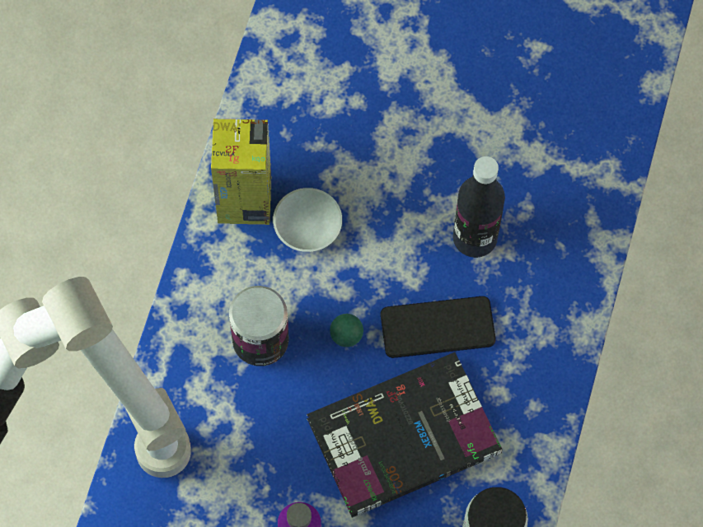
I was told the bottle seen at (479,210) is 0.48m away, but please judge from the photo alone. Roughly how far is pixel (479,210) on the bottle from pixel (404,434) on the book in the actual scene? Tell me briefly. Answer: Around 0.3m.
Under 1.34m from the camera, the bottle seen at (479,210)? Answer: No
